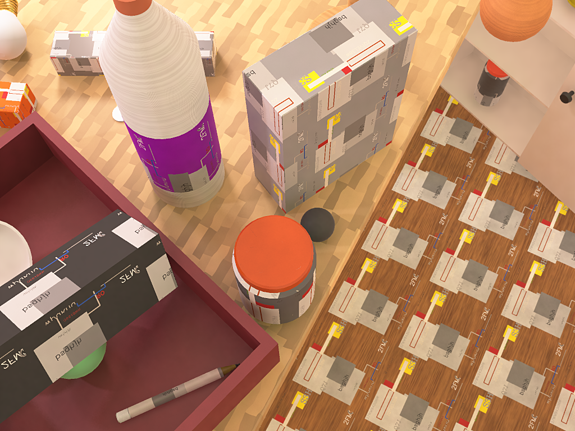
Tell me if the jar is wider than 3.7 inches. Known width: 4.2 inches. yes
